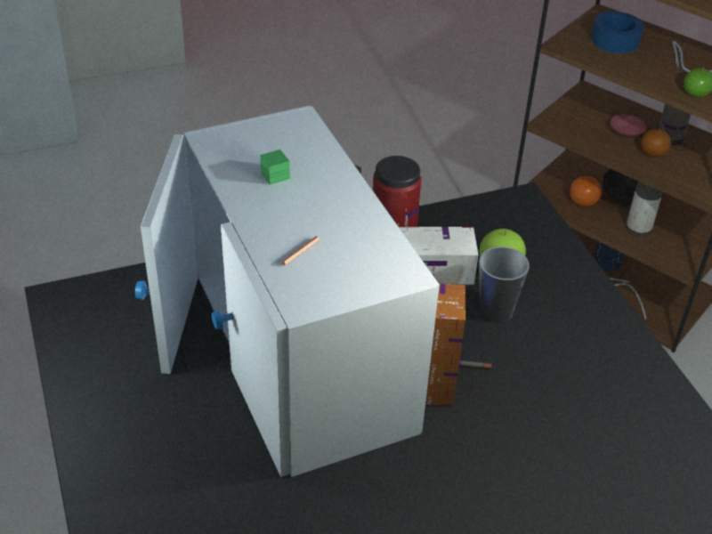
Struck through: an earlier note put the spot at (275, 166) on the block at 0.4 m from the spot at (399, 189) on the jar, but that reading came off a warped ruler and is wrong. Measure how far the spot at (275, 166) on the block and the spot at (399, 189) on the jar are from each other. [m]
0.35 m
